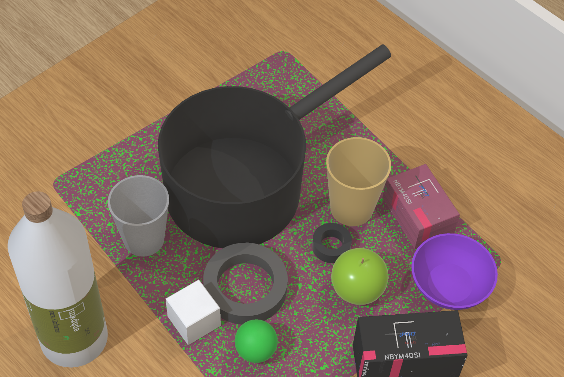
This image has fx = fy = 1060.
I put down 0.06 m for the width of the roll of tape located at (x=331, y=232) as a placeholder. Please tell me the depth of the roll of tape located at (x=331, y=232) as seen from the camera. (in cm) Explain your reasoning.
True size ≈ 5.8 cm
Edge pixels: (315, 254), (345, 228)
Size in pixels = √((345 − 315)² + (254 − 228)²) = 40 px
Distance from the camera = focal length × true size / size in pixels = 1060 × 5.8 / 40 = 153.7 cm
